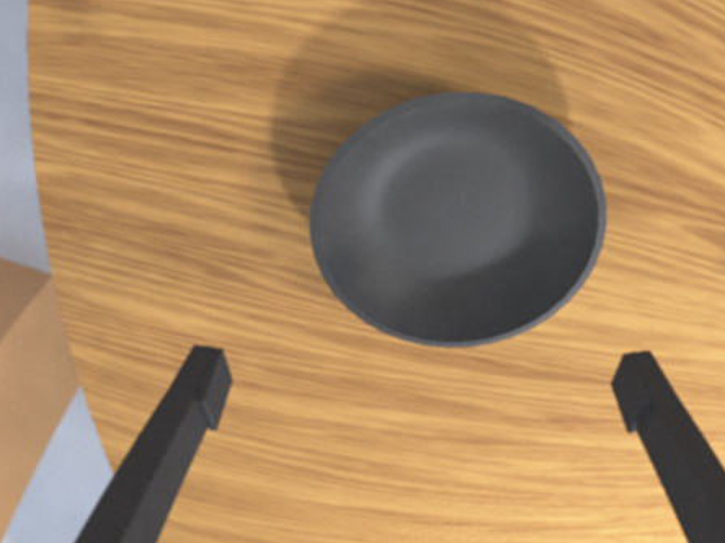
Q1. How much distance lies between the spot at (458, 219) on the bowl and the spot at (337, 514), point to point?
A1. 10 inches

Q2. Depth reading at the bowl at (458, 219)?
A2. 7.1 inches

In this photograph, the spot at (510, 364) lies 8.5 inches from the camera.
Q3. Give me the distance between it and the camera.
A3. 8.5 inches

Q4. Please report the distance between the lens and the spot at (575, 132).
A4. 5.9 inches

